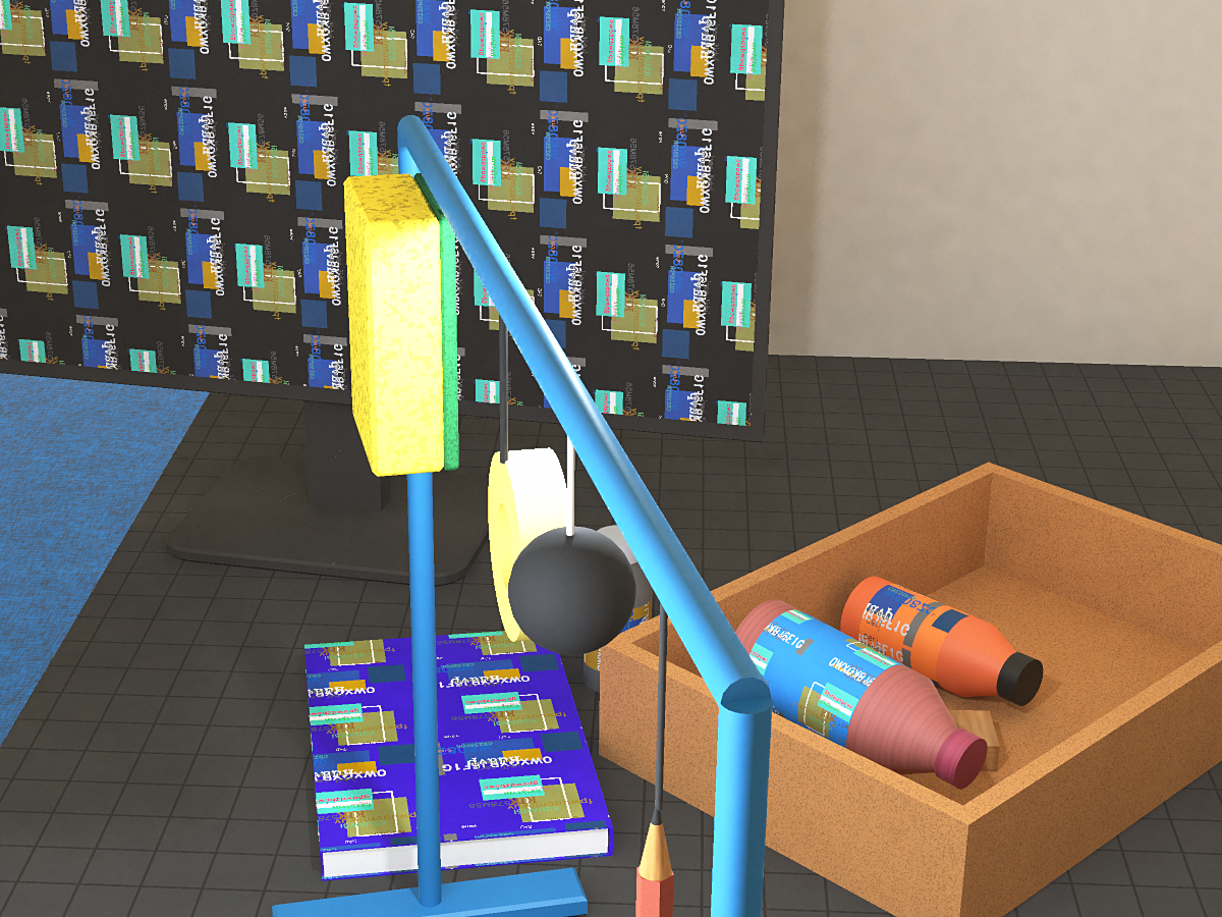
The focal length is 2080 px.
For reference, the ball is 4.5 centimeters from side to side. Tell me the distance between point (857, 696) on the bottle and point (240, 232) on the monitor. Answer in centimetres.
A string stretched from point (857, 696) on the bottle to point (240, 232) on the monitor would measure 66.5 cm.
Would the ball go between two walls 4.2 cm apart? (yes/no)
No
